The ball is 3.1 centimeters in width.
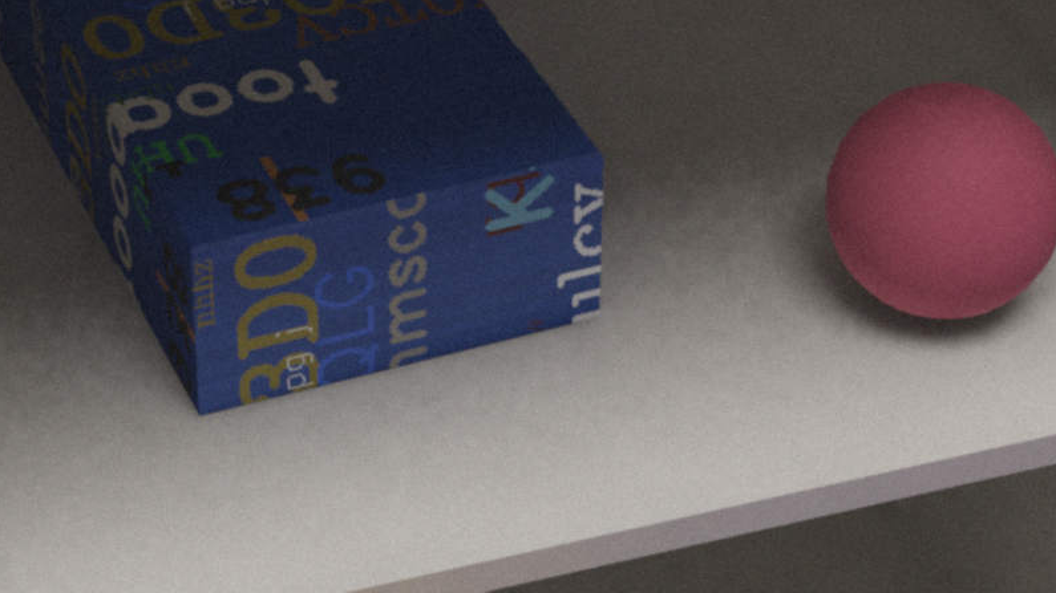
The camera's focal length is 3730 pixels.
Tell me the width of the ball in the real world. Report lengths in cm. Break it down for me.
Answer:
Actual span = 3.1 cm (as stated)
No estimate is needed, so the answer is 3.1 cm.
